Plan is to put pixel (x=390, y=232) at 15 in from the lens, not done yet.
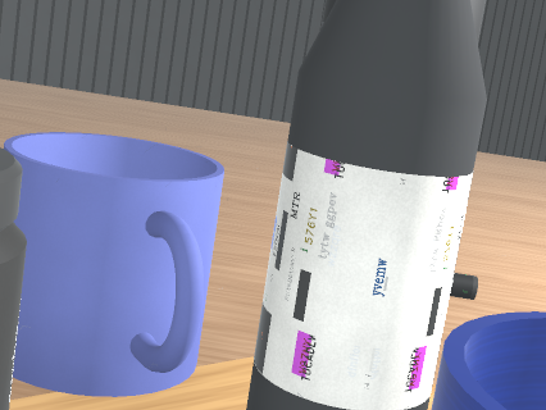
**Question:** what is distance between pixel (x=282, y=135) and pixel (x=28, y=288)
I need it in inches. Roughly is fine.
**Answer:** 30

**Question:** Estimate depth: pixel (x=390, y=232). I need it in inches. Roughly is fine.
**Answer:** 11

